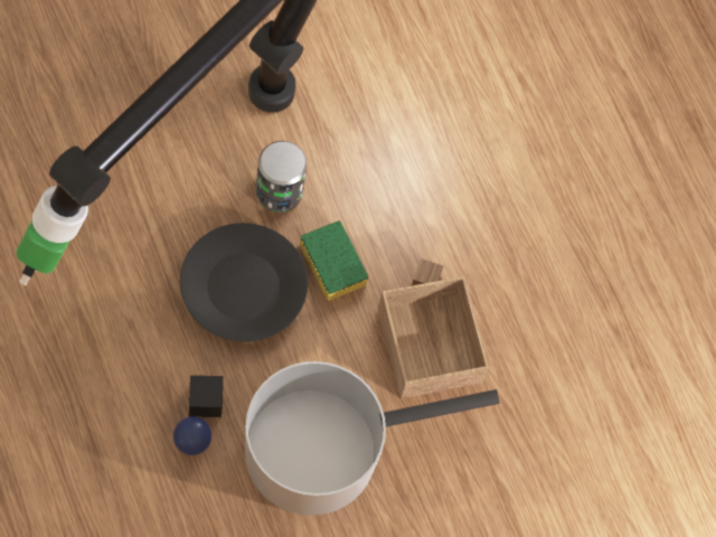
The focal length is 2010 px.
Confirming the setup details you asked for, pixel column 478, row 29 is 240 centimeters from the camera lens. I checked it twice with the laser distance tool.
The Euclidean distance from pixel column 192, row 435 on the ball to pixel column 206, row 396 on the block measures 5 centimeters.
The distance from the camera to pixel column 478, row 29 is 240 centimeters.
